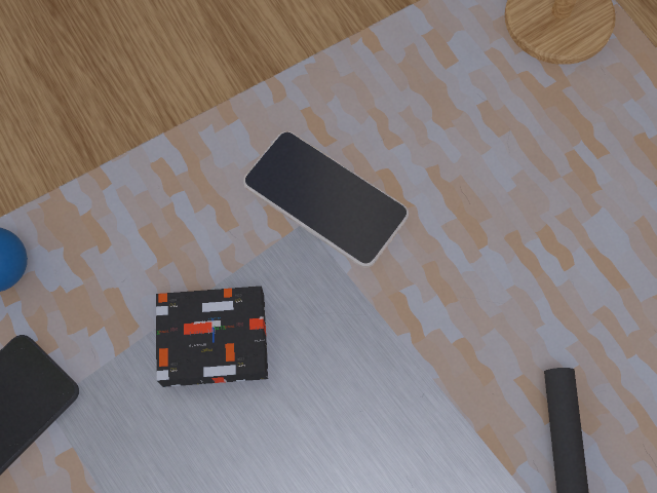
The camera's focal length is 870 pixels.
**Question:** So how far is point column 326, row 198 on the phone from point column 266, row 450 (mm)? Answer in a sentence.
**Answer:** Between point column 326, row 198 on the phone and point column 266, row 450, the distance is 227mm.

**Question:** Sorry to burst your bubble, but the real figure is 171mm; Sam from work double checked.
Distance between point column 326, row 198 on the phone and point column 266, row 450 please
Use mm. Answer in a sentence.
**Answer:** A straight line from point column 326, row 198 on the phone to point column 266, row 450 would be 171mm long.

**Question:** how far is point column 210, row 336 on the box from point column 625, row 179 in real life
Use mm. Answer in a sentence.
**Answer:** Going straight from point column 210, row 336 on the box to point column 625, row 179 covers 302mm.

